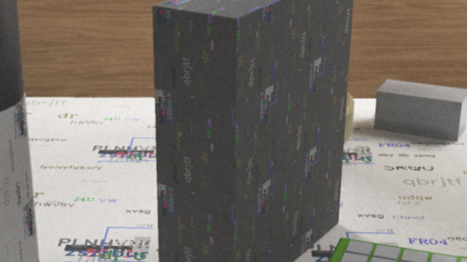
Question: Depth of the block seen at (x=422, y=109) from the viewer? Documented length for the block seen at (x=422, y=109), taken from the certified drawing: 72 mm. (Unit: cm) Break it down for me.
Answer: Real span = 7.2 cm (your figure)
Opposite edges: (376, 104), (466, 116)
Span in pixels = √((466 − 376)² + (116 − 104)²) = 91 px
Focal length ≈ 970 px
Depth = focal length × real span ÷ span in pixels = 970 × 7.2 ÷ 91 = 76.7 cm
